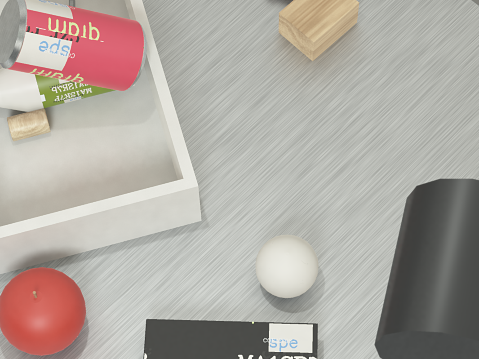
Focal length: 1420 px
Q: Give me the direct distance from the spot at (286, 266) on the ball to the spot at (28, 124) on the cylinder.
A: about 0.9 feet
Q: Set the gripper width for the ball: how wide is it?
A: about 0.2 feet
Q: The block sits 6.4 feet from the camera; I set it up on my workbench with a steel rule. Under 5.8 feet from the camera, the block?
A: no
